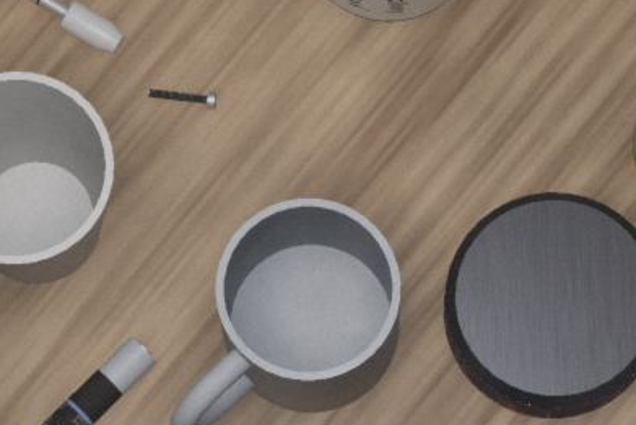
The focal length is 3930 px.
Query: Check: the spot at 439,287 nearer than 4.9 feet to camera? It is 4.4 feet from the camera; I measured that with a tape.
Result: yes
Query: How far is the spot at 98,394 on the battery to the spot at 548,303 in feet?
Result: 0.5 feet
